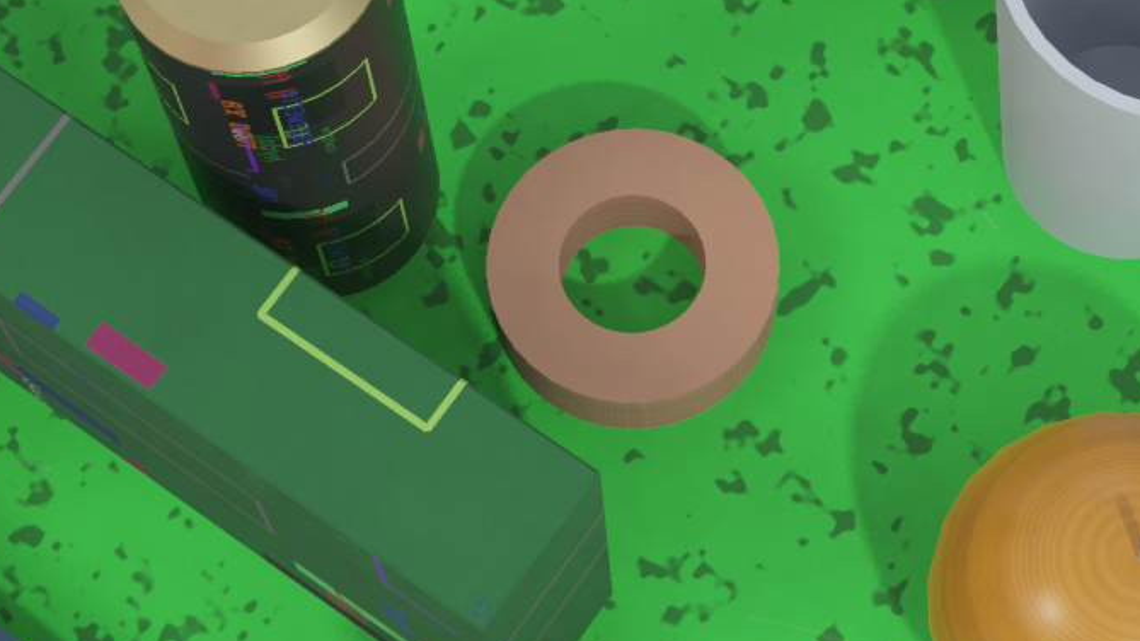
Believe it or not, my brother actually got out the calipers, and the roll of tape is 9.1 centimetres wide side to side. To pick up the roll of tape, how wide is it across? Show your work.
Physical size: about 9.1 cm (from the question)
Answer: 9.1 cm
